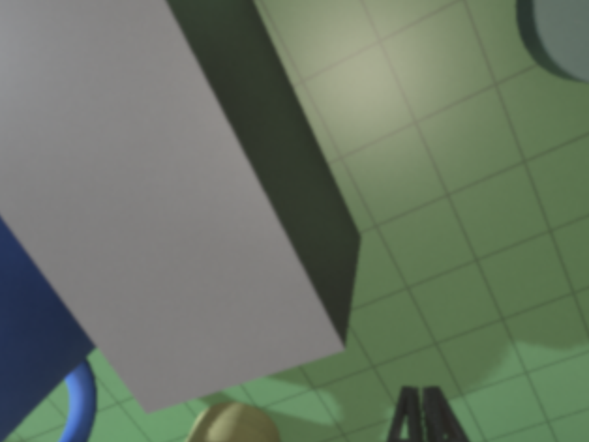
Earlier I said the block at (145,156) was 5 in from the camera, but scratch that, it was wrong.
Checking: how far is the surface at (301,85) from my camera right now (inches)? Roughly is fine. Approx. 6 in
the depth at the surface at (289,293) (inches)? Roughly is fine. Approx. 4 in
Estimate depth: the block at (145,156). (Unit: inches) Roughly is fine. Approx. 4 in
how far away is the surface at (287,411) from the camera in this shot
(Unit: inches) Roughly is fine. Approx. 9 in
